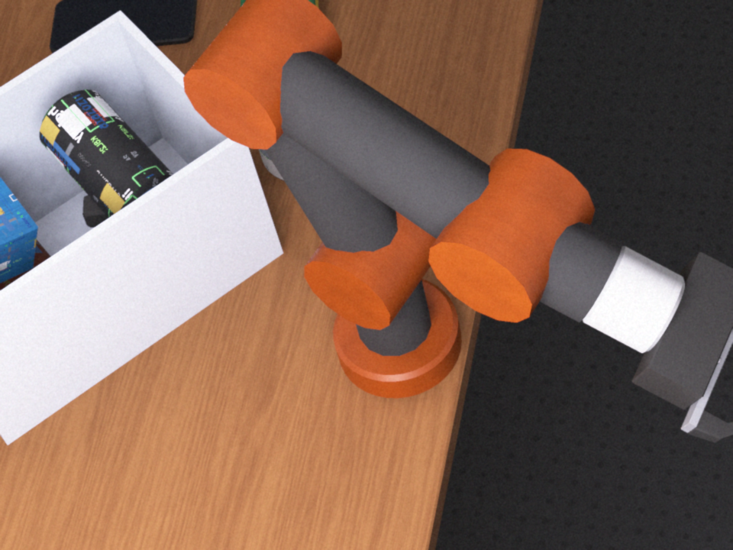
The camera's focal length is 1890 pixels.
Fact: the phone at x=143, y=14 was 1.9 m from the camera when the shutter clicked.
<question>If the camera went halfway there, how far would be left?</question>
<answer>0.95 m</answer>
